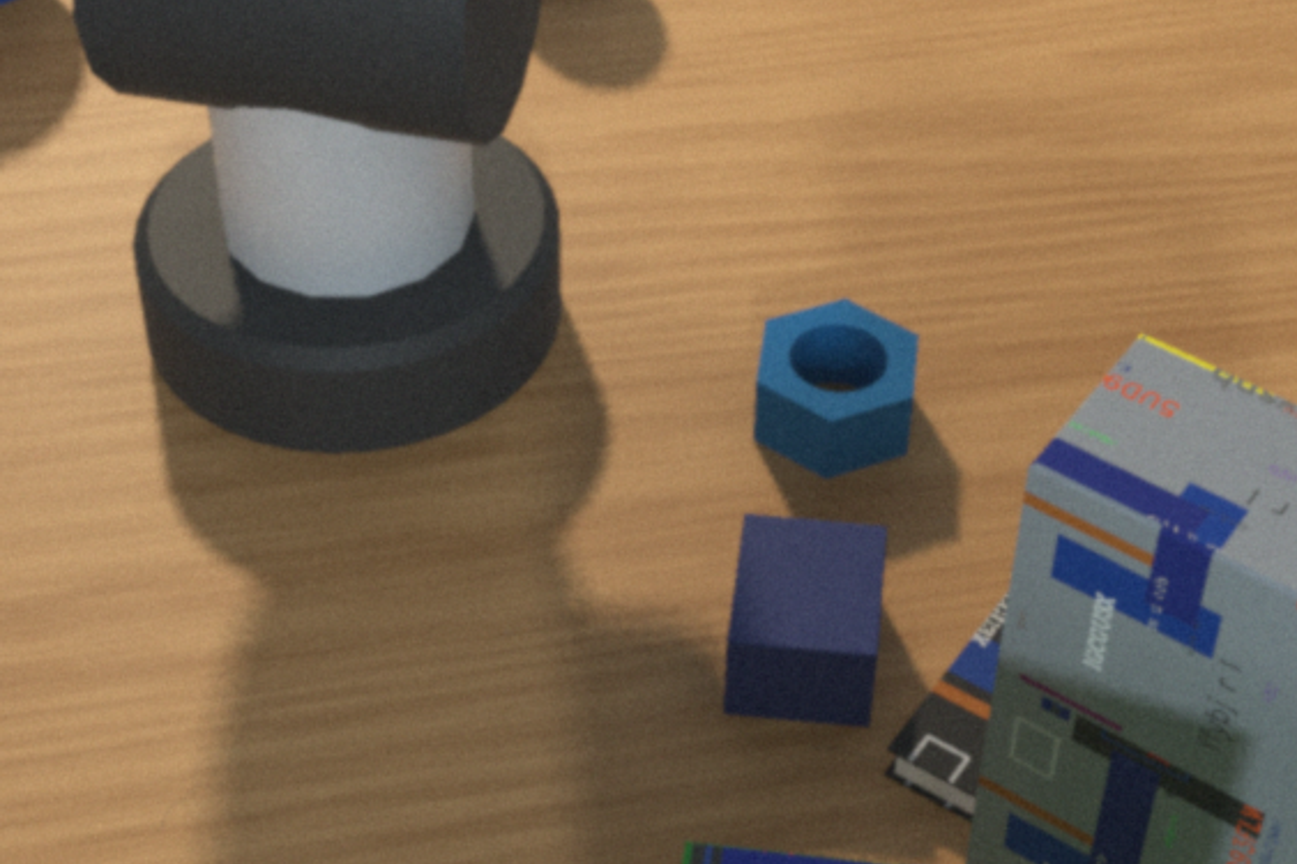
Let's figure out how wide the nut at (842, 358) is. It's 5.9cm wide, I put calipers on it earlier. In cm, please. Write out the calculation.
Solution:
Actual span = 5.9 cm (as stated)
Answer: 5.9 cm
